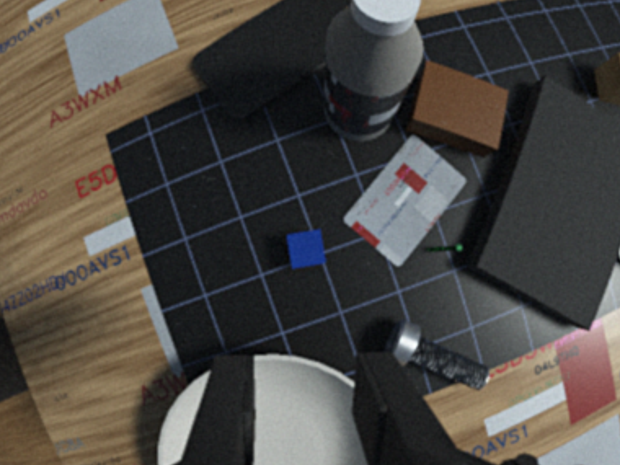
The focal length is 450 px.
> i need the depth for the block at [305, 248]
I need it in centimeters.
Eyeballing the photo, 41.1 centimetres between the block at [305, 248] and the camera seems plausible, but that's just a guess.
about 30.2 cm
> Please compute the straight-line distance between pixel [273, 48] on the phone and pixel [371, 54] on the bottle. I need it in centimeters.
about 14.7 cm
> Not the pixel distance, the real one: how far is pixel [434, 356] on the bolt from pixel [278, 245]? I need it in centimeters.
about 13.8 cm
